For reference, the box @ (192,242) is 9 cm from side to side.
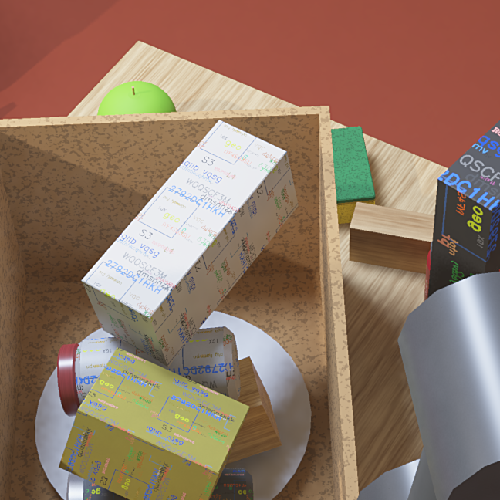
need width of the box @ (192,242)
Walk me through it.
Real size ≈ 9.0 cm, as given
So the width is 9.0 cm.
